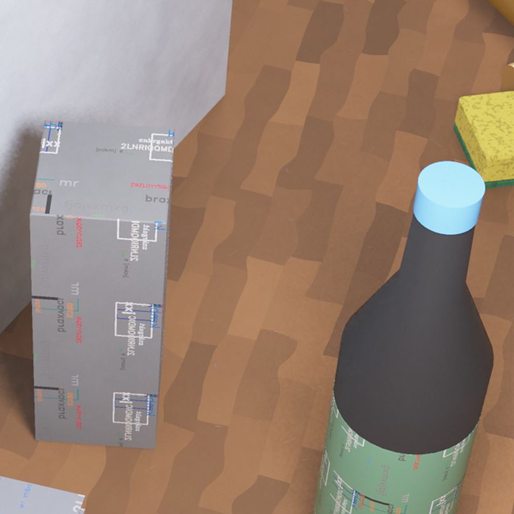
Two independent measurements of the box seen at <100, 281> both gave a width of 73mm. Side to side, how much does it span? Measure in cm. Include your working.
True span = 7.3 cm, as given
There's nothing to calculate: the width is 7.3 cm.
